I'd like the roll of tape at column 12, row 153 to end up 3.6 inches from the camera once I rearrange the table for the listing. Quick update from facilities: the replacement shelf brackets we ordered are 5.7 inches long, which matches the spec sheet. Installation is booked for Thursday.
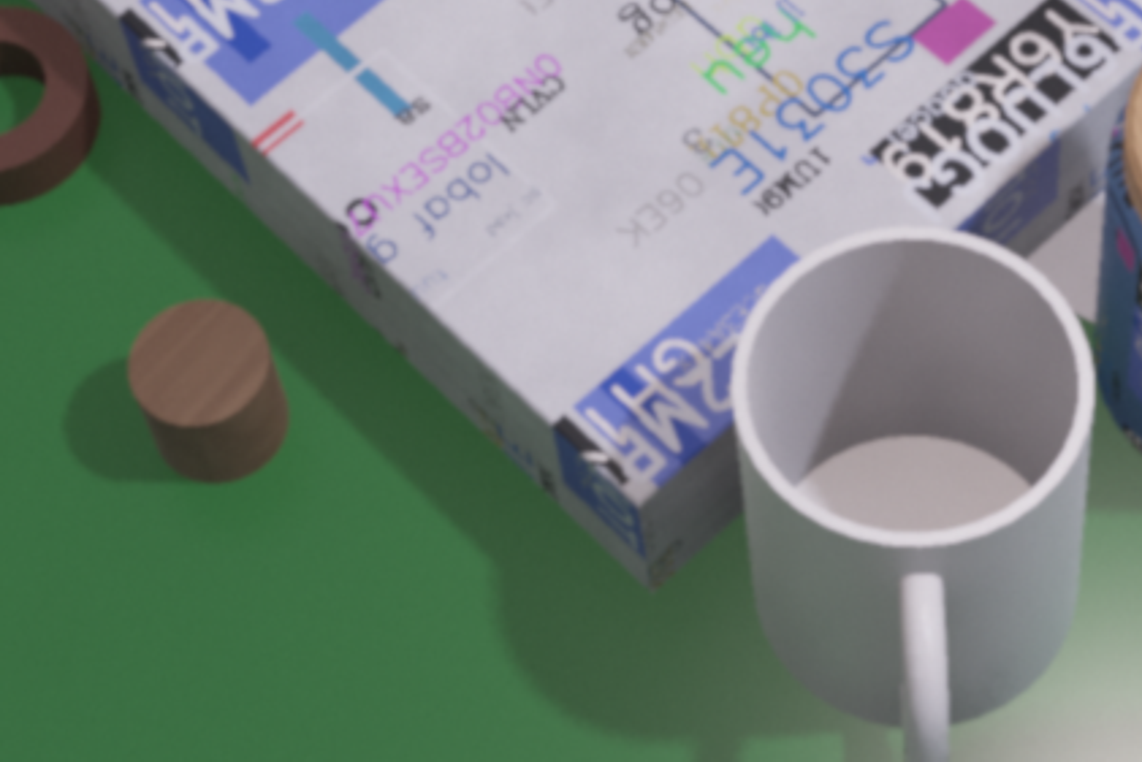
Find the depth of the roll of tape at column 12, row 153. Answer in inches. 38.2 inches
